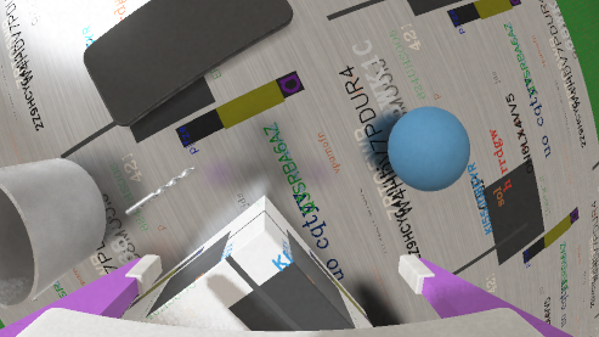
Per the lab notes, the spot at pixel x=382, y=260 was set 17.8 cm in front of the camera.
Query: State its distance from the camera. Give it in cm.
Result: 17.8 cm
